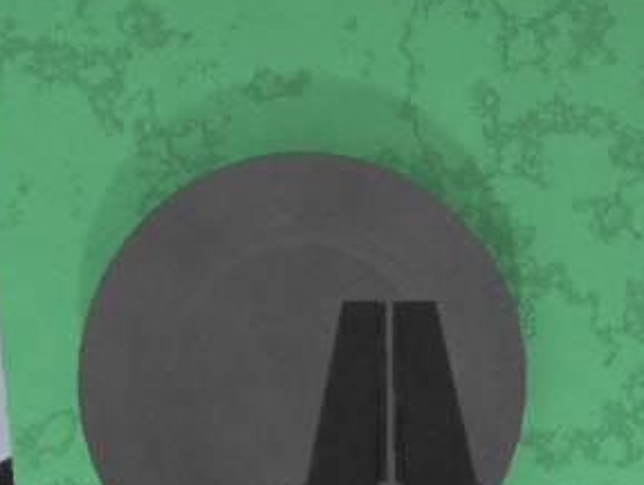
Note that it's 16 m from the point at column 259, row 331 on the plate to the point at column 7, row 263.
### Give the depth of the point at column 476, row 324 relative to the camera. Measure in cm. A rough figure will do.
36 centimeters

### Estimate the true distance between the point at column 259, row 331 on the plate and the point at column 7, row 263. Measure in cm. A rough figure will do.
I think there's been a mix-up: it looks like 16 centimeters, not 16 m.

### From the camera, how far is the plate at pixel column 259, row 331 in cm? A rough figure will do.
38 centimeters

